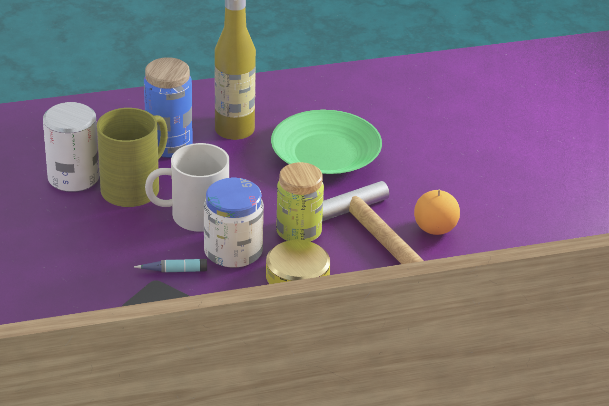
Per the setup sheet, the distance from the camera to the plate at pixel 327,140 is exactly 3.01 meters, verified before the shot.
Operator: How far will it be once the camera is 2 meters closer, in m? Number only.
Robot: 1.01
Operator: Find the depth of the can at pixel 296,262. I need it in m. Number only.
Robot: 2.66
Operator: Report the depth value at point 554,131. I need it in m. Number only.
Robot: 3.07
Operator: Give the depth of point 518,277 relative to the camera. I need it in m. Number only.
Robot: 2.11
